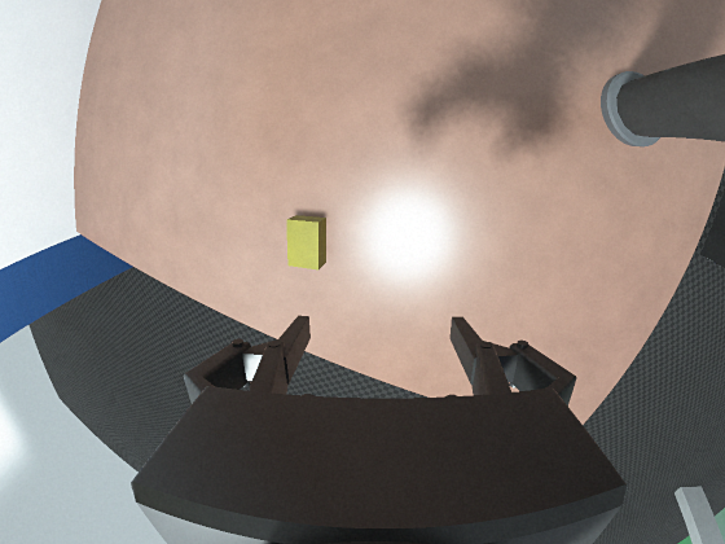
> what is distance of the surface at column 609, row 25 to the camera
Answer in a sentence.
In camera coordinates, the surface at column 609, row 25 has a depth of 22 cm.
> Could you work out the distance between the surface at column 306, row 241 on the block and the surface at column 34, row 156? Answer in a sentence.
The distance from the surface at column 306, row 241 on the block to the surface at column 34, row 156 is 65 cm.
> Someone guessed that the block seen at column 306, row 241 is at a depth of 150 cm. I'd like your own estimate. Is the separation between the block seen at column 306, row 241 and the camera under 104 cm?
yep
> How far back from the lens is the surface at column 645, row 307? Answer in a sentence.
Along the camera's viewing axis, the surface at column 645, row 307 is 32 cm out.
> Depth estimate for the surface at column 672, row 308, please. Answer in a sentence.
The camera is separated from the surface at column 672, row 308 by 87 cm.
